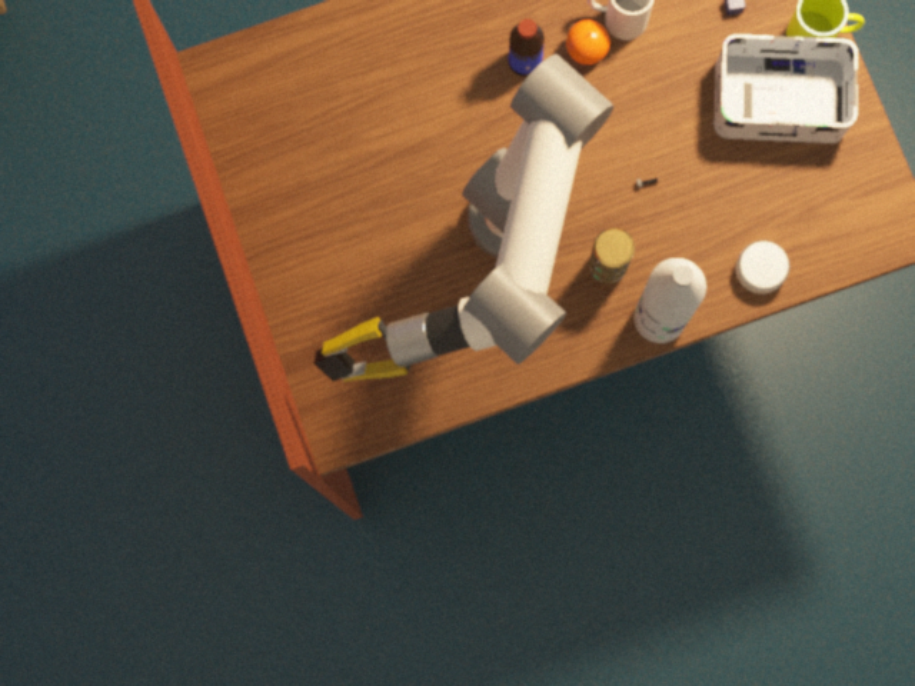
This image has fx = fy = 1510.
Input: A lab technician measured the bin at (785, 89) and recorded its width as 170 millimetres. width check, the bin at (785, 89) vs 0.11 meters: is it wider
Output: Yes
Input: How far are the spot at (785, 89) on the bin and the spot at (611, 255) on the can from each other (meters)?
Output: About 0.33 meters
